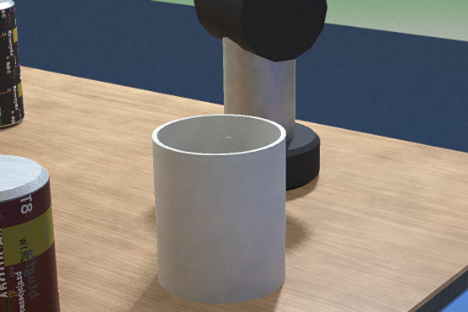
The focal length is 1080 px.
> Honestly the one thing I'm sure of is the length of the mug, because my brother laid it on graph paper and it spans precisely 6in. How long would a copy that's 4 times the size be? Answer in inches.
24
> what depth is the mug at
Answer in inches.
31
